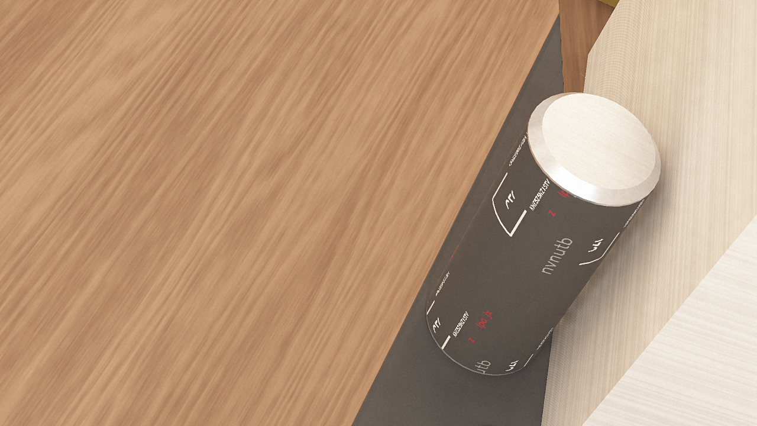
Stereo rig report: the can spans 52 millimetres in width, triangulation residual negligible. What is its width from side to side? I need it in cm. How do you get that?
True span = 5.2 cm (your figure)
So the width is 5.2 cm.
